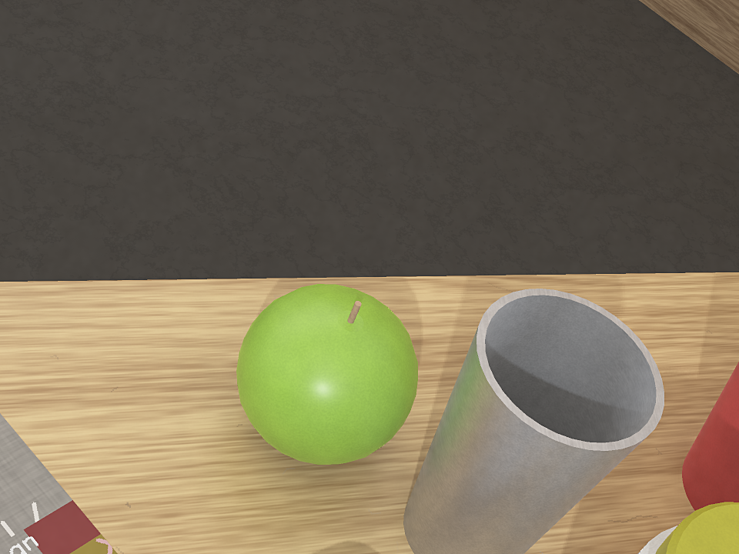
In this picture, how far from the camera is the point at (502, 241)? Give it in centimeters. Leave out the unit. 204.5
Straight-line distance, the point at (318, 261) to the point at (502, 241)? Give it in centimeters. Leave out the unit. 36.3
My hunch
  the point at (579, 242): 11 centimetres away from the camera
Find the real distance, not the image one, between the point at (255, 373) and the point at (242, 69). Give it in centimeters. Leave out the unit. 179.2
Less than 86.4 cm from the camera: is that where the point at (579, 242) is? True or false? False.
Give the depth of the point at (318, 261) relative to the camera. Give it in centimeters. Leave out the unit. 187.8
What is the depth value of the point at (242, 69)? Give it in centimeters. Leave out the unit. 215.8
